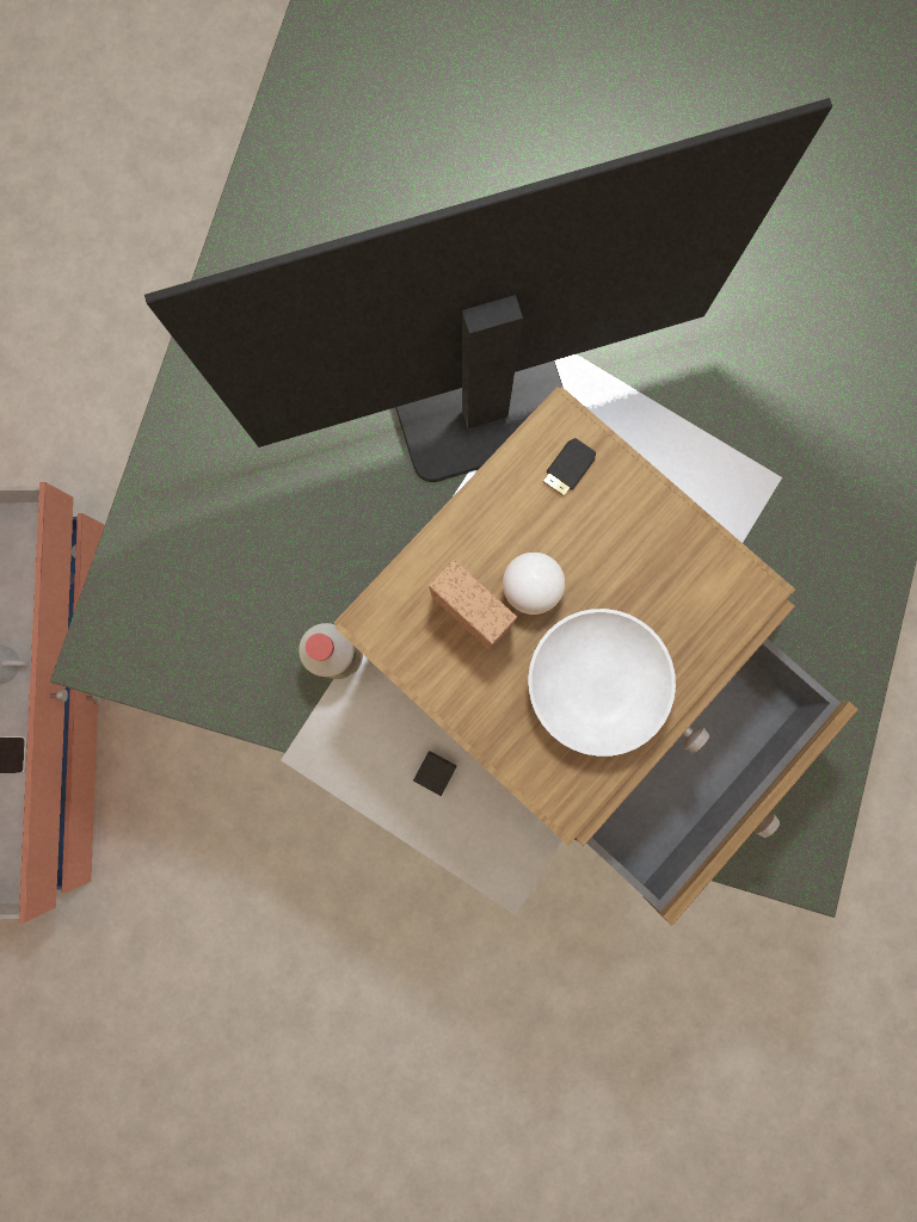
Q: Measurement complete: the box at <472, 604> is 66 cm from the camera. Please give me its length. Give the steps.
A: Distance: about 66.0 cm (your figure)
Opposite edges: (439, 575), (504, 634)
Size in pixels = sqrt((504 - 439)^2 + (634 - 575)^2) = 88 px
Focal length: about 810 px
Actual size = distance * size in pixels / focal length = 66.0 * 88 / 810 = 7.2 cm
